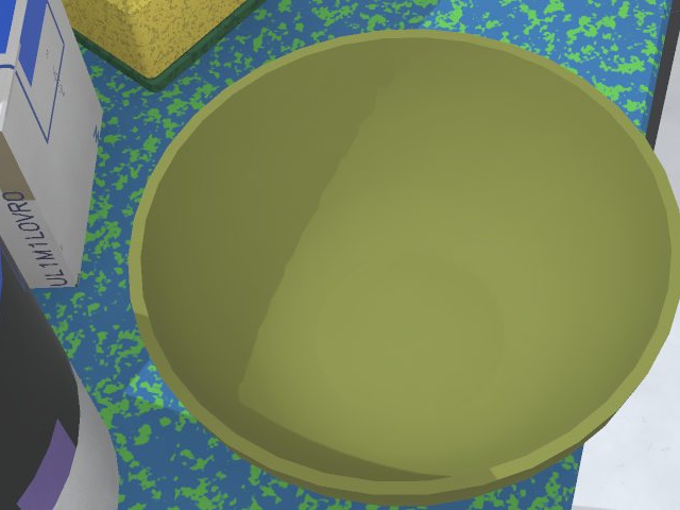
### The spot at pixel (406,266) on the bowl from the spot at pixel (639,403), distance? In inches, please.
28.1 in

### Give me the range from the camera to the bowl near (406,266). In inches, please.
13.6 in

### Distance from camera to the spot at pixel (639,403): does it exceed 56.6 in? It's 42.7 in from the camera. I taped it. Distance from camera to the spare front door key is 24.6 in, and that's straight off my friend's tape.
no

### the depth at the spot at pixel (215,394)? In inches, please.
12.7 in

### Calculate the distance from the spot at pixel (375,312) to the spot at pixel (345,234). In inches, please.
1.1 in

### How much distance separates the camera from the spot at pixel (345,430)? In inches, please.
13.5 in

